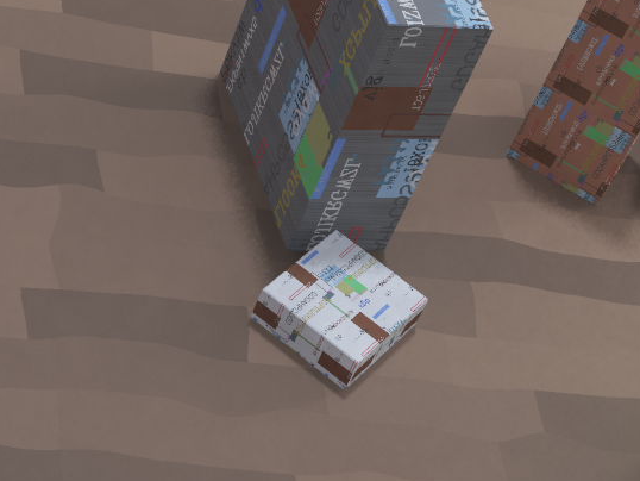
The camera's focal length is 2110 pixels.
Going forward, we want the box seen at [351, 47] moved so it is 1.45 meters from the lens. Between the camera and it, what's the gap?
1.22 meters
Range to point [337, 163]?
1.26 meters
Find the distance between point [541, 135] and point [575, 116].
0.03 meters
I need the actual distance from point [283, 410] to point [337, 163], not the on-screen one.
0.15 meters
